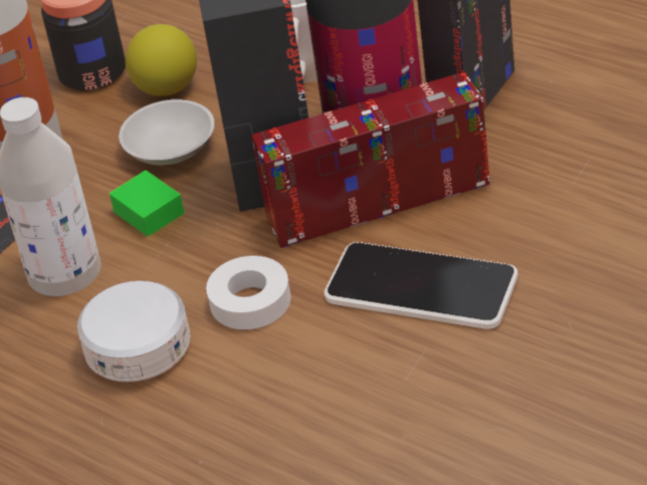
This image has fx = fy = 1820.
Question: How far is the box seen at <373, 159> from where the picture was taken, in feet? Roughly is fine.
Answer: About 5 feet

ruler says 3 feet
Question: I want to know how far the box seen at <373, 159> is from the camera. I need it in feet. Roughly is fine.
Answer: 3 feet

